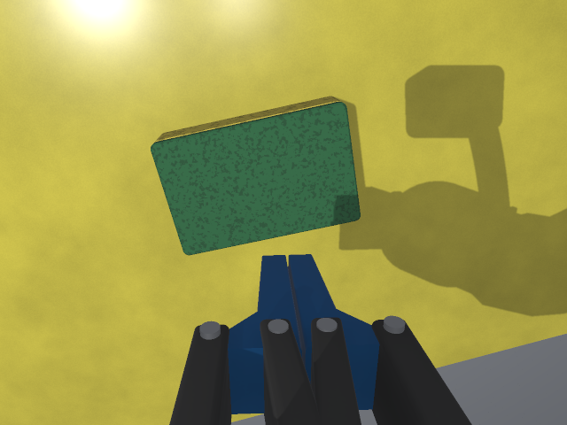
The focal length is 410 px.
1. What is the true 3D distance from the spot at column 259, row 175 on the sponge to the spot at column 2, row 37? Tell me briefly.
Looks like 0.167 m.
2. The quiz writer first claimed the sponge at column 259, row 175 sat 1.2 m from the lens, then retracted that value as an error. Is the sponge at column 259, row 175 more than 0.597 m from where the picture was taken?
no
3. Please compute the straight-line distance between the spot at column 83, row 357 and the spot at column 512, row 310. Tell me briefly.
Somewhere around 0.339 m.
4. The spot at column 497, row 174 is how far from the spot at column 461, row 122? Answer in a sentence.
The distance is about 0.048 m.
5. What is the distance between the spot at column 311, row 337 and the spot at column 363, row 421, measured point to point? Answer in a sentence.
My estimate is 1.739 m.
